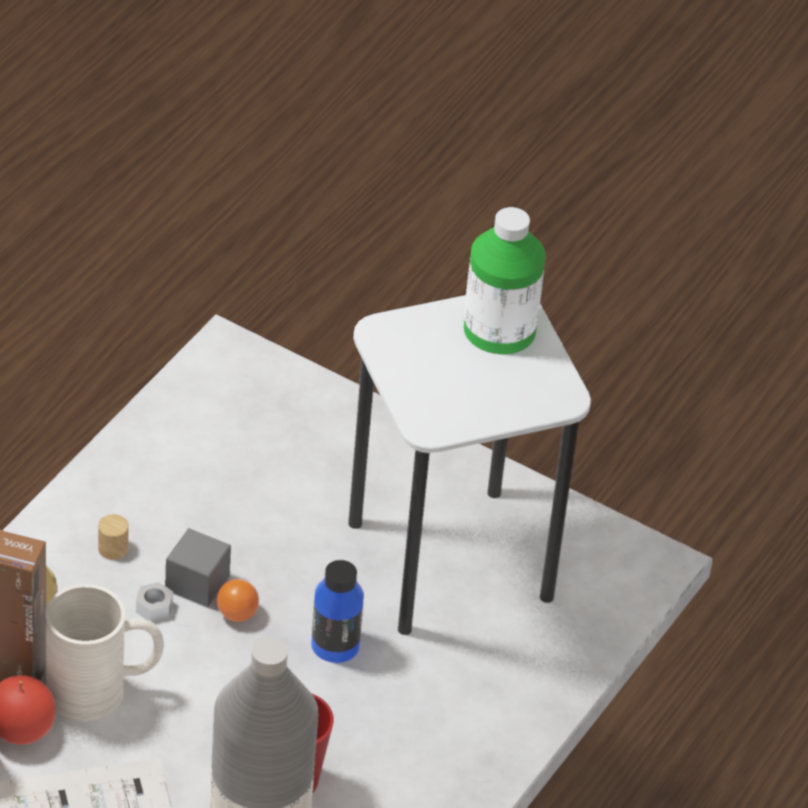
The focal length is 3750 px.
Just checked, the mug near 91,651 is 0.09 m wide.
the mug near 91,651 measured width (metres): 0.09
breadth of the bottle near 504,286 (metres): 0.05
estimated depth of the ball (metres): 2.82
